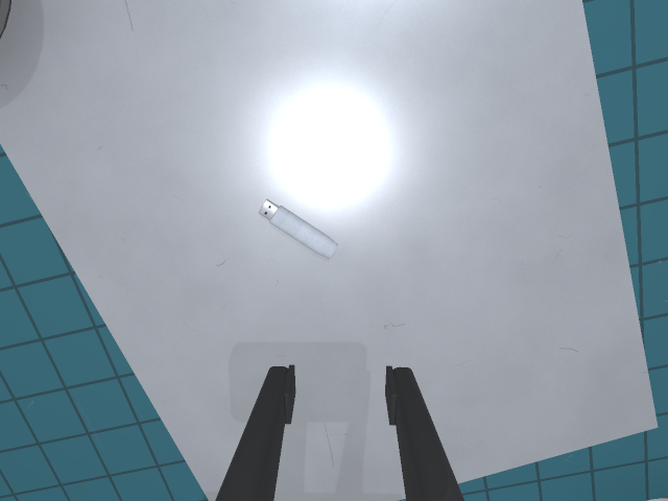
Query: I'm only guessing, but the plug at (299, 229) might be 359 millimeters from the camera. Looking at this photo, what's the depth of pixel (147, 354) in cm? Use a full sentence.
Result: The range from the camera to pixel (147, 354) is 22.1 cm.
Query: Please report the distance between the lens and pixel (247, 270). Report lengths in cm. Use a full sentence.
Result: The depth of pixel (247, 270) is 20.7 cm.
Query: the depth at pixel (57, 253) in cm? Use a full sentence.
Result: Seen from the camera, pixel (57, 253) lies at a depth of 20.5 cm.
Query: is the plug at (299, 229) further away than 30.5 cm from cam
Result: No.
